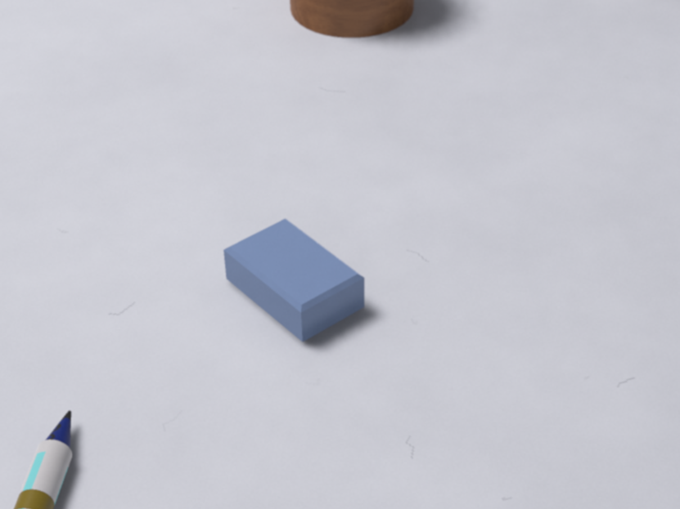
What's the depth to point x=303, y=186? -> About 48.4 centimeters.
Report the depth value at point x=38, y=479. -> About 36.4 centimeters.
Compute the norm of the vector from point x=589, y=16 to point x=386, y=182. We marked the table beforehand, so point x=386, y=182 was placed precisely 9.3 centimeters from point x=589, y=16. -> 9.3 centimeters.
